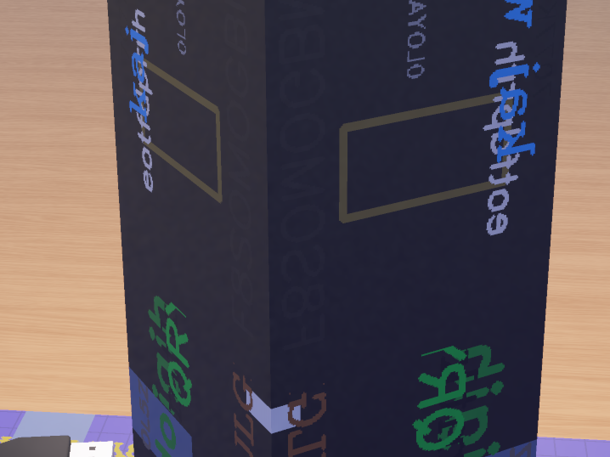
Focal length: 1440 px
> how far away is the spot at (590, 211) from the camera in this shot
The depth is 105.4 inches.
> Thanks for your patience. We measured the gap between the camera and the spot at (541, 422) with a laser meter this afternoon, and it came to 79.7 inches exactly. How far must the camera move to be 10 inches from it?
It works out to 69.7 inches.
